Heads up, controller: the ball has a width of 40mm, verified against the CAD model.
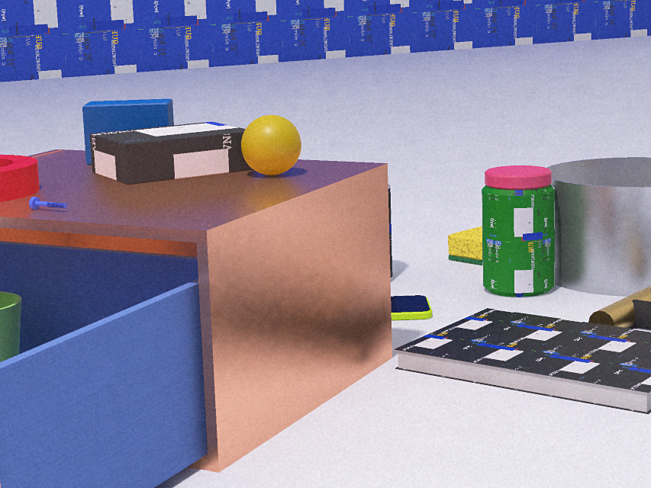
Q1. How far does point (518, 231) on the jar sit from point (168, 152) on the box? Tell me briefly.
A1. Straight line: 345mm.

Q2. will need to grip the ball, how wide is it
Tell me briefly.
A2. 40mm

